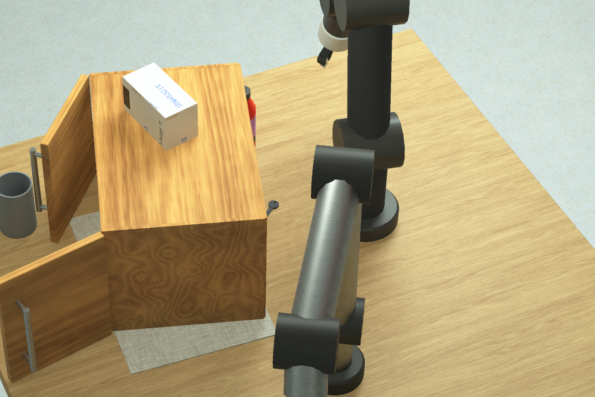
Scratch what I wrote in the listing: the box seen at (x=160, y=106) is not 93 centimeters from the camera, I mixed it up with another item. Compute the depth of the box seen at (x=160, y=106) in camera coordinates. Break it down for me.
Real span ≈ 9.4 cm
Endpoints: (141, 125), (179, 87)
Apparent span = sqrt((179 - 141)^2 + (125 - 87)^2) = 54 px
Focal length ≈ 1690 px
Distance from the camera = focal length * real span / apparent span = 1690 * 9.4 / 54 = 294.2 cm
